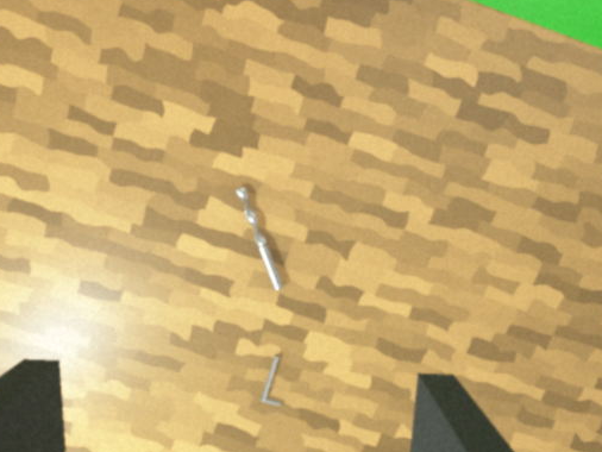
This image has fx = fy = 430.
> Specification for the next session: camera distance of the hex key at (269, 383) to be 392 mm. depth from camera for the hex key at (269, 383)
395 mm
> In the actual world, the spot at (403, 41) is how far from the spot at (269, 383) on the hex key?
323 mm
